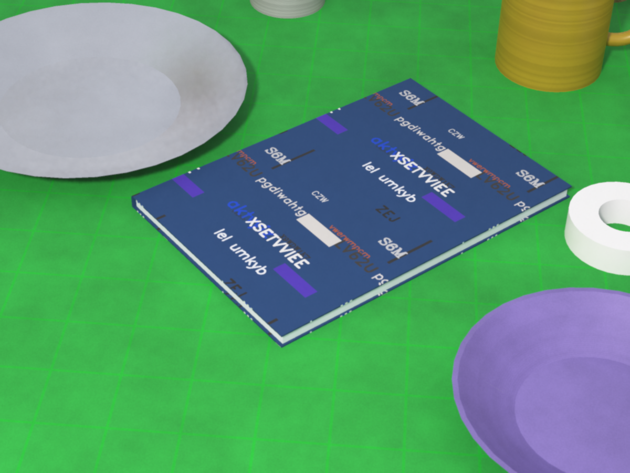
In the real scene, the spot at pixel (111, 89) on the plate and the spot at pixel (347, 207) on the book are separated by 215mm, point to point.
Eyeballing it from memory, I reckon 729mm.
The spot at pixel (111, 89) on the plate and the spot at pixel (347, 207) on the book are 215mm apart.
